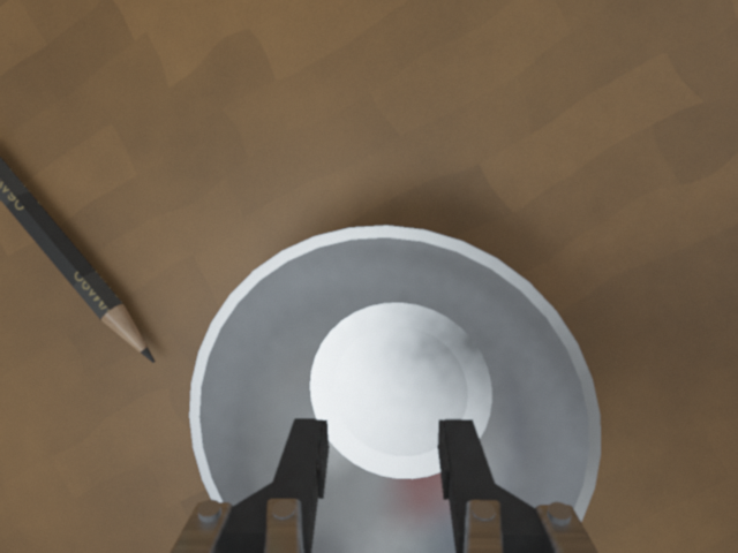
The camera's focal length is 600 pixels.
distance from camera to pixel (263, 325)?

It's 19cm away.

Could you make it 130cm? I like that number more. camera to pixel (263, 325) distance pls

The camera is 19cm from pixel (263, 325).

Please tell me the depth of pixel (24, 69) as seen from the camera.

I'd say 21.5cm.

